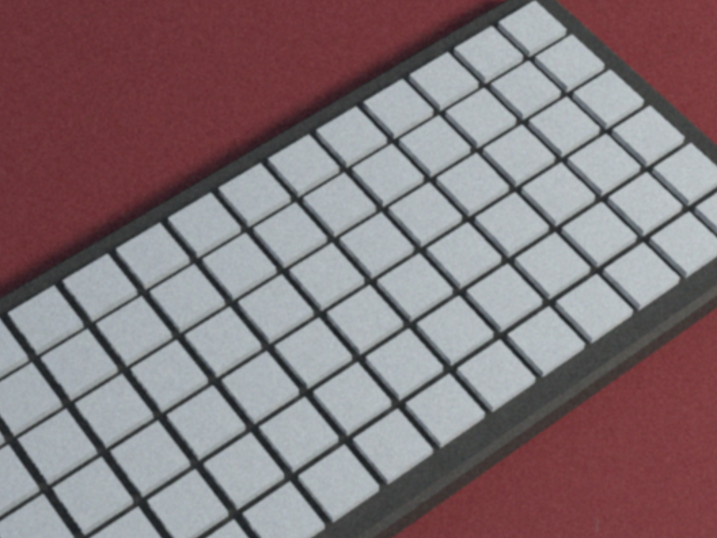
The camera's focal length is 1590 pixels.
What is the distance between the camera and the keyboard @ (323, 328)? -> roughly 46.8 cm
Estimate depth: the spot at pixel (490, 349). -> roughly 46.5 cm
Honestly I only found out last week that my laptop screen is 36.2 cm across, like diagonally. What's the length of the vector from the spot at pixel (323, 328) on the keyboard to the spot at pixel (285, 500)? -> roughly 5.6 cm
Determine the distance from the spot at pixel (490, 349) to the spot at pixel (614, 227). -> roughly 5.9 cm
